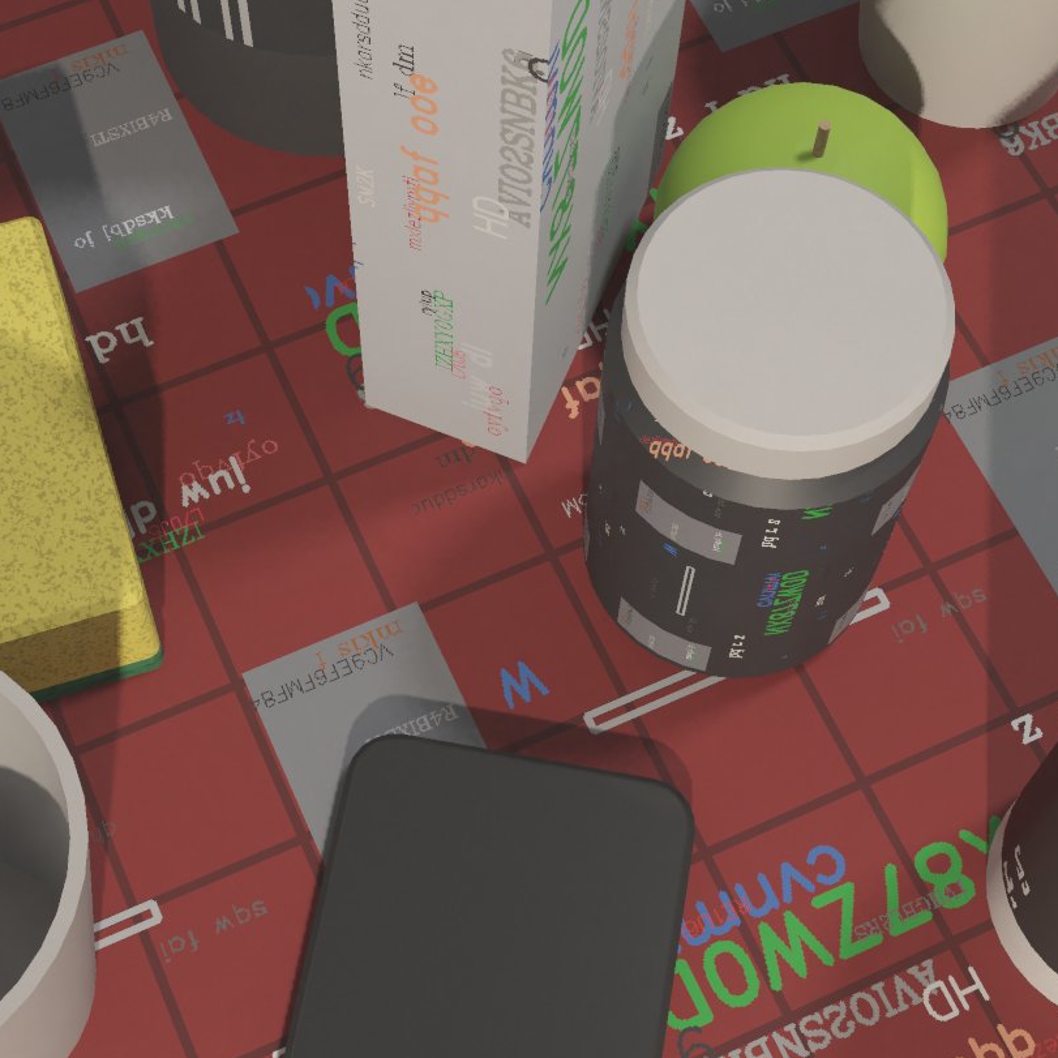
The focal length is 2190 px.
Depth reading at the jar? 38.1 centimeters.
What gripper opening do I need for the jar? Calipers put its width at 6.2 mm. It looks closer to 6.2 centimeters, so I'd double-check that 6.2 mm.
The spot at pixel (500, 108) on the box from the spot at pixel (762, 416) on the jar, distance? 7.1 centimeters.
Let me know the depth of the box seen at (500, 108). 38.2 centimeters.
